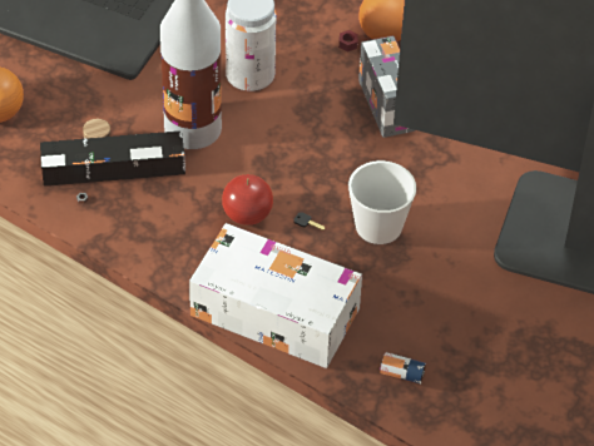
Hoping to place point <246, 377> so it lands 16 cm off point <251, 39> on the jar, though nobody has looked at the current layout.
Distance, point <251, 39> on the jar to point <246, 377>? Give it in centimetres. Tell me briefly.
The vector from point <251, 39> on the jar to point <246, 377> has a length of 71cm.
